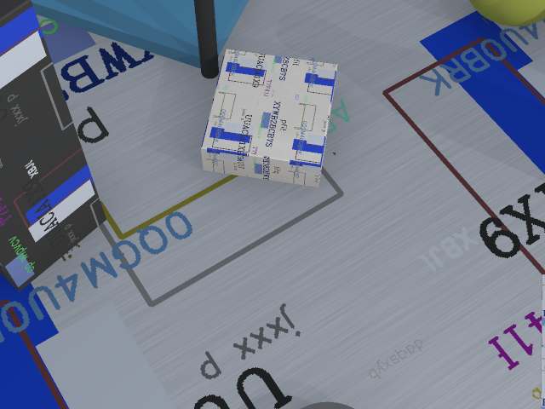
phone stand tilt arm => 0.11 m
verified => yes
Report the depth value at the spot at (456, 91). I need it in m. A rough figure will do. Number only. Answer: 0.59
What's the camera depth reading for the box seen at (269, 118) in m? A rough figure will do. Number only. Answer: 0.54
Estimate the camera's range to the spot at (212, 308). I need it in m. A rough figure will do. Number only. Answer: 0.51
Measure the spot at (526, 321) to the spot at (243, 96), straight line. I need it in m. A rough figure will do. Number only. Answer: 0.23
